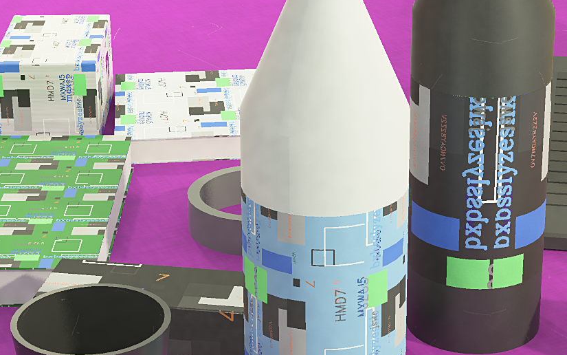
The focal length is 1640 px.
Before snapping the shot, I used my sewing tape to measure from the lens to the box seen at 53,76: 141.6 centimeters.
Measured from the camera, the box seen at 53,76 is 141.6 centimeters away.
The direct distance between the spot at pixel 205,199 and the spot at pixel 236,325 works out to 25.2 centimeters.
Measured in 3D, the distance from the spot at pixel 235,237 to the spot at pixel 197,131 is 20.4 centimeters.
